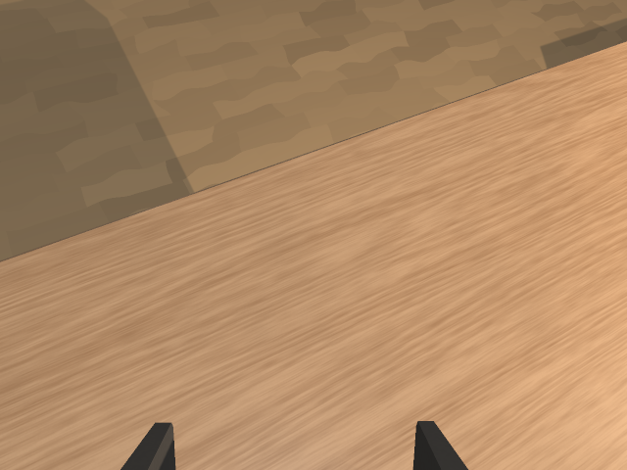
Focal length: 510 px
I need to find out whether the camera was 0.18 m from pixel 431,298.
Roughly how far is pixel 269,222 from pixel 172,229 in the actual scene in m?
0.056
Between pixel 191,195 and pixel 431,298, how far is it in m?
0.155
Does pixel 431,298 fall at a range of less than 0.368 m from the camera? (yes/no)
yes
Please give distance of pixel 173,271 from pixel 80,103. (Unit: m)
0.987
